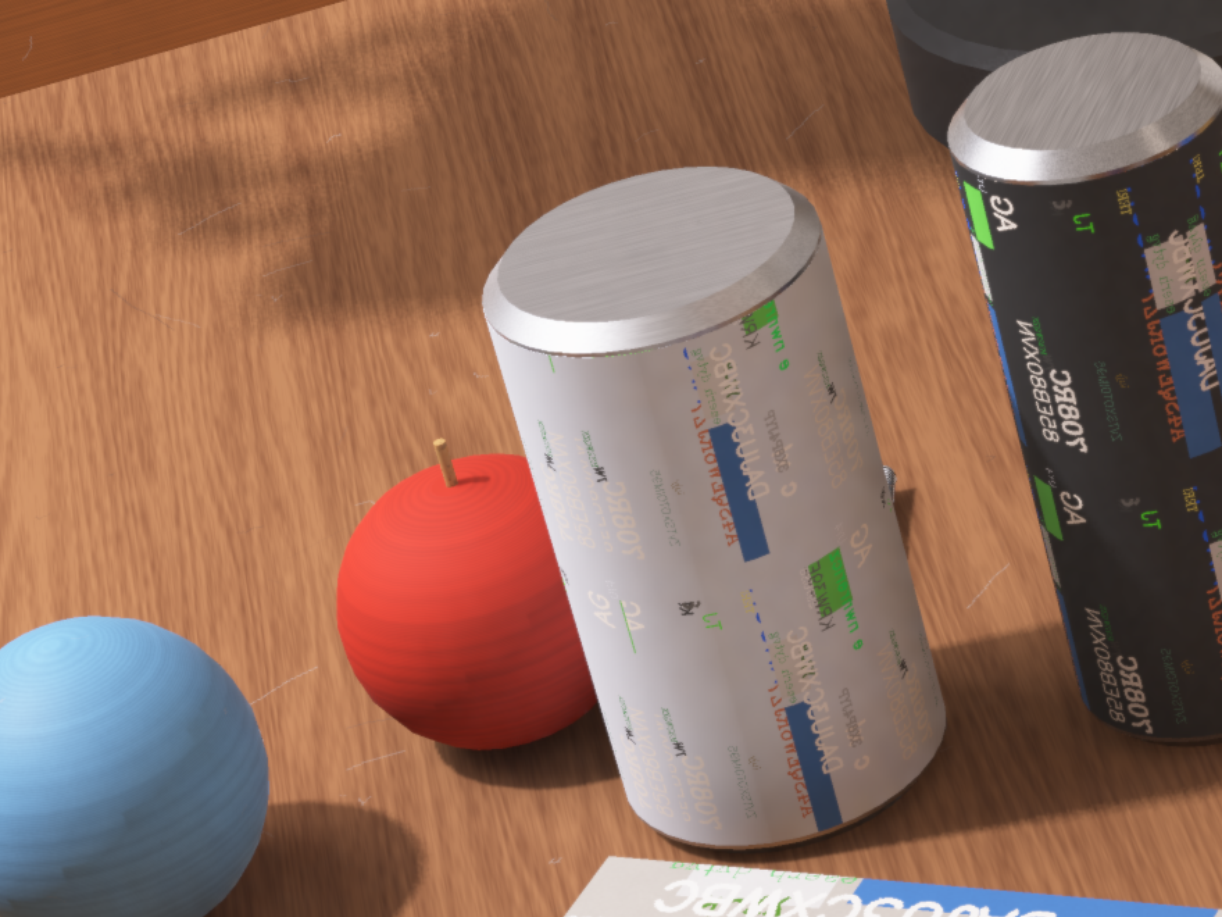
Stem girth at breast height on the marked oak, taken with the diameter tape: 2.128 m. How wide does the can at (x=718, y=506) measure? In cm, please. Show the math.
Distance ≈ 102.4 cm
Edge pixels: (557, 557), (882, 464)
Apparent size = √((882 − 557)² + (557 − 464)²) = 338 px
Focal length ≈ 5330 px
True size = distance × apparent size / focal length = 102.4 × 338 / 5330 = 6.5 cm
